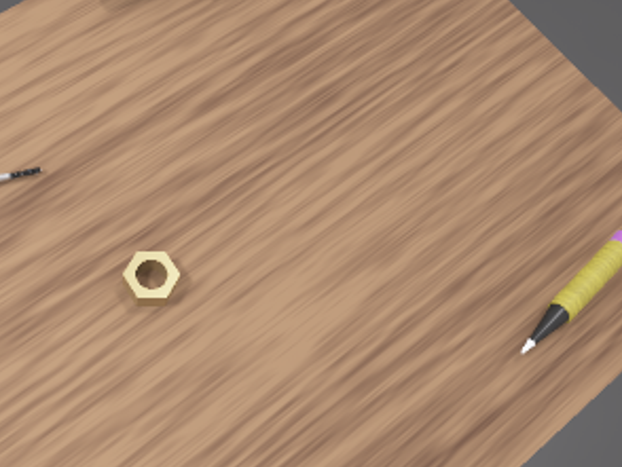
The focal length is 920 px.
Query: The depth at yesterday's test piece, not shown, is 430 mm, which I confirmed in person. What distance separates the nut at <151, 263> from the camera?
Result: about 477 mm
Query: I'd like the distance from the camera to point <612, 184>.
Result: about 572 mm
